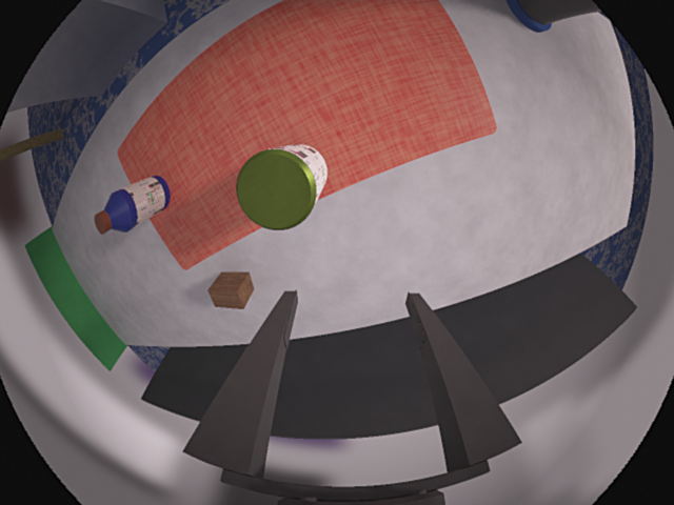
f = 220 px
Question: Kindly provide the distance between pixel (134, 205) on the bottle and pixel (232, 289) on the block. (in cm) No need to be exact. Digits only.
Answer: 20

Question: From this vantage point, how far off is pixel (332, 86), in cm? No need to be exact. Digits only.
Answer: 22

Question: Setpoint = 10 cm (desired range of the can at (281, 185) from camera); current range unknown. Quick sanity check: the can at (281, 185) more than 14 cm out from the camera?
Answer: yes

